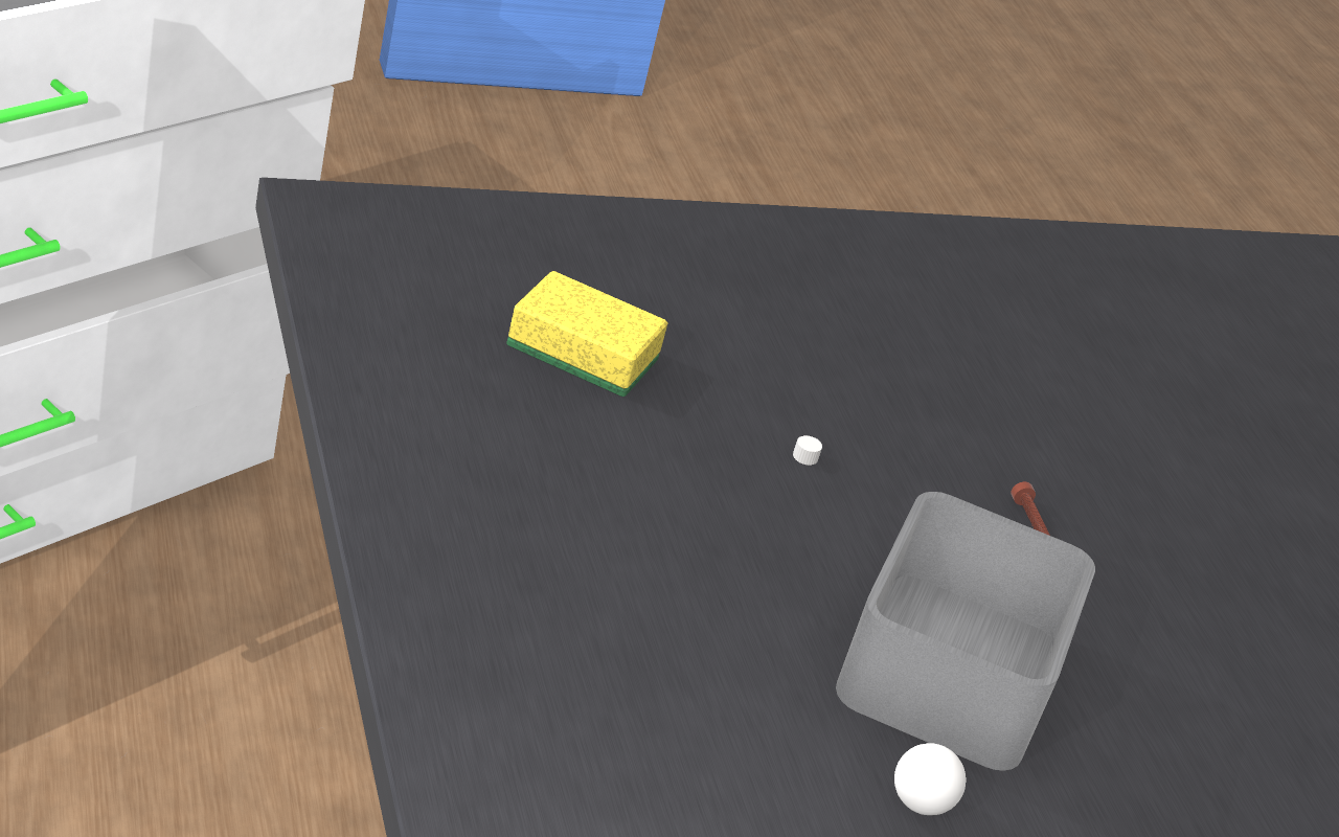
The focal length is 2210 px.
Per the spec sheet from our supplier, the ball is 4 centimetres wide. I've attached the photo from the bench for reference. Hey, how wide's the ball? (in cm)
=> No need to estimate: it's 4 centimetres.
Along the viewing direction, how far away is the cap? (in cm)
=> The camera is 153 centimetres from the cap.
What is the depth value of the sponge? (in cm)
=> That's 154 centimetres.
